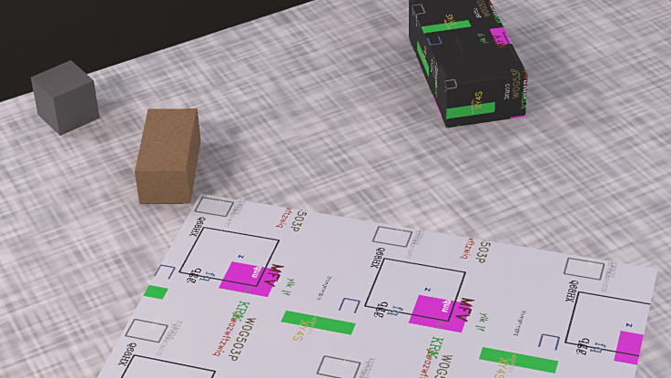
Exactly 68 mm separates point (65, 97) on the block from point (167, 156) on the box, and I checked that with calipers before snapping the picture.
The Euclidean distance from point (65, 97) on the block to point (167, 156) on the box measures 68 mm.
